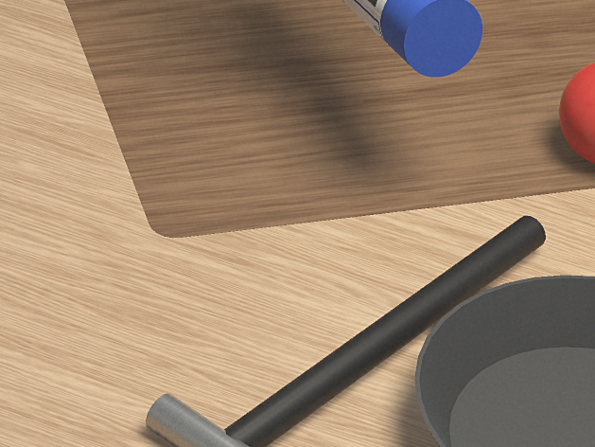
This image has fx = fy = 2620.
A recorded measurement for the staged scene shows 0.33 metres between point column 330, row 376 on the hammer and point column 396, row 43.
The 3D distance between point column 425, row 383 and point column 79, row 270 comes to 0.36 metres.
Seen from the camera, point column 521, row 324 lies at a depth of 2.33 metres.
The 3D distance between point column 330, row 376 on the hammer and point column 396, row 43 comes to 0.33 metres.
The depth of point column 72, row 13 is 2.7 metres.
